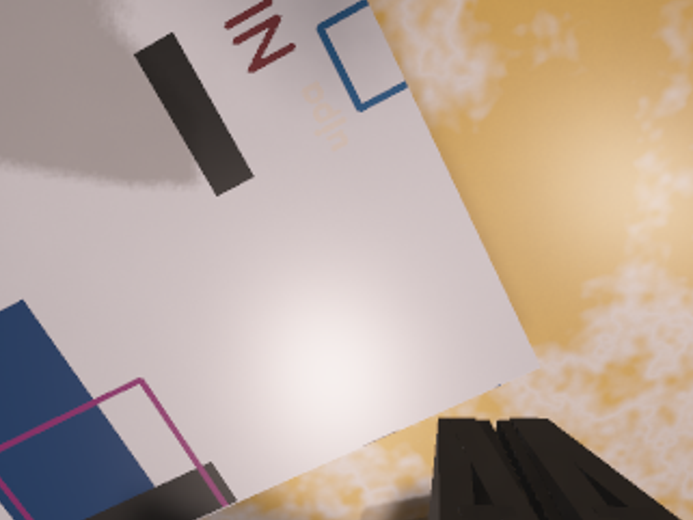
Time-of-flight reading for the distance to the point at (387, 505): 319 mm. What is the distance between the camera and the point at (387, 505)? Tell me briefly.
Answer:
The depth is 319 mm.
